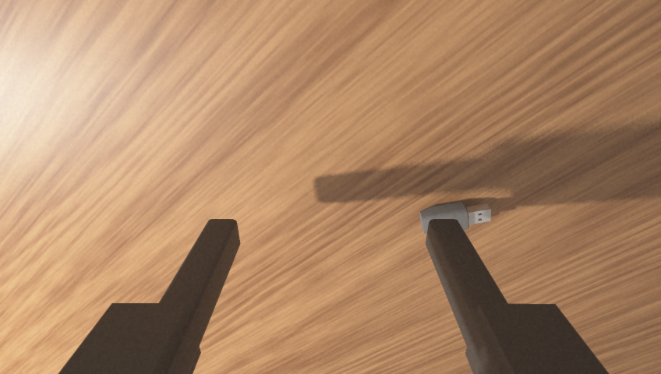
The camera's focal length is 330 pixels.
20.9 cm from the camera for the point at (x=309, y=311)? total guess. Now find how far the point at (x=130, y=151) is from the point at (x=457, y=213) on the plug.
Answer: Roughly 17.3 cm.
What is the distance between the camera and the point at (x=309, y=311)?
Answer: Roughly 23.4 cm.
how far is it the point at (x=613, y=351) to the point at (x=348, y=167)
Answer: Roughly 25.1 cm.
